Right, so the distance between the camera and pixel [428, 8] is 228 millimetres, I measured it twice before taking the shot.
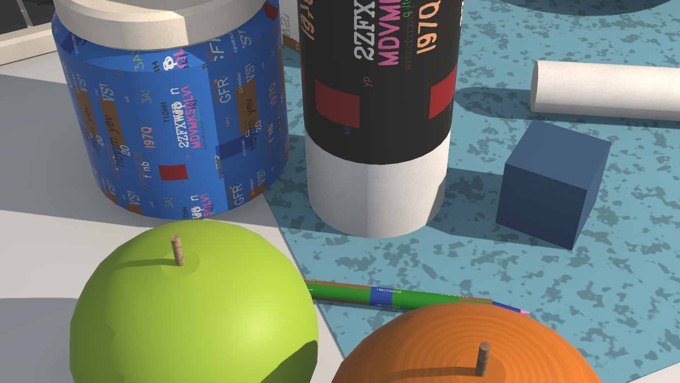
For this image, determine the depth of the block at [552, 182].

Roughly 267 millimetres.

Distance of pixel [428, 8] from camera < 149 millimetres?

No.

